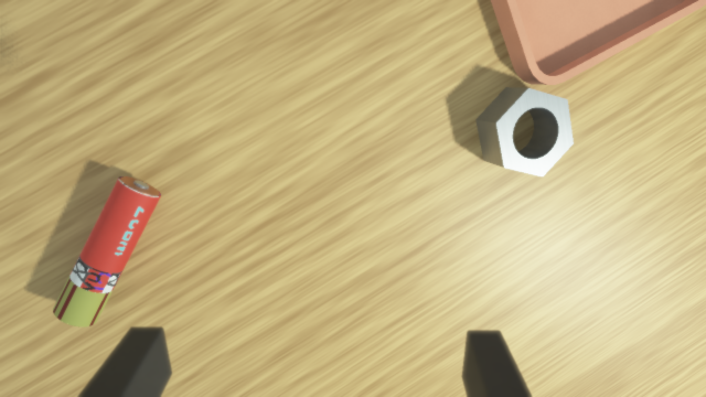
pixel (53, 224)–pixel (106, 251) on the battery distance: 3.2 cm
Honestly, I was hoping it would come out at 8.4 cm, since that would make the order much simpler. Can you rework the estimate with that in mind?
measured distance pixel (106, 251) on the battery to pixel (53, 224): 3.2 cm
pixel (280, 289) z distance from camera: 23.9 cm
